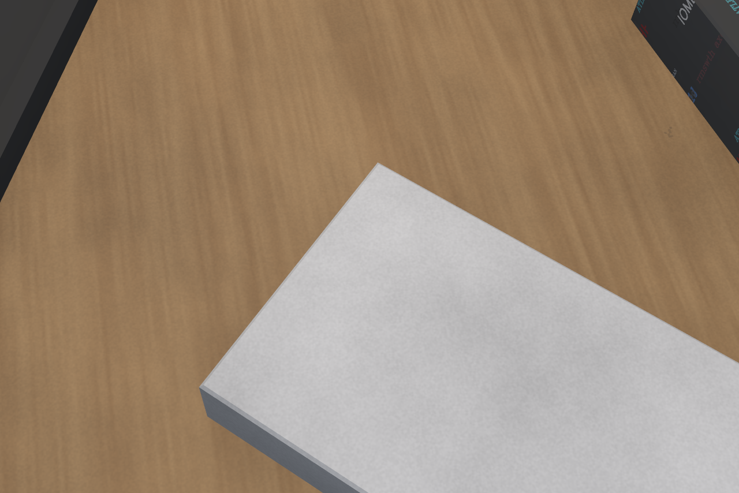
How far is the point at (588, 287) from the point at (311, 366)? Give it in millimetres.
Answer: 71
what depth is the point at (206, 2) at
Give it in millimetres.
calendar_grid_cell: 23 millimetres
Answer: 313
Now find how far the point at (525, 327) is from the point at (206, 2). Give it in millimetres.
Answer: 151
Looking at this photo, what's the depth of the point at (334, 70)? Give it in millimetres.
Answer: 302
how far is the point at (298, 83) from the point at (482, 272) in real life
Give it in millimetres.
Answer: 91
